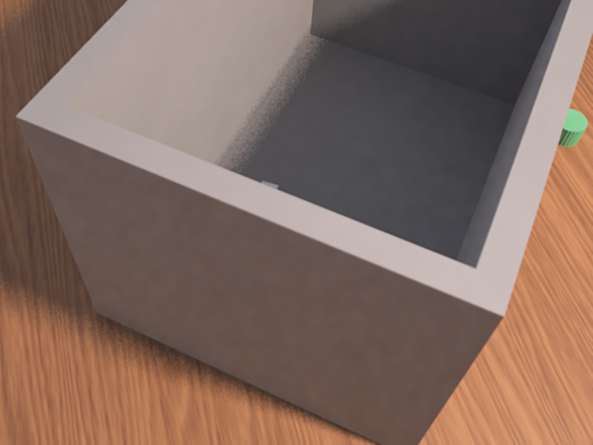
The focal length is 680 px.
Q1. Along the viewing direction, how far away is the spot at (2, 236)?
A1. 17 inches

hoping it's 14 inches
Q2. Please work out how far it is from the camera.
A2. 17 inches

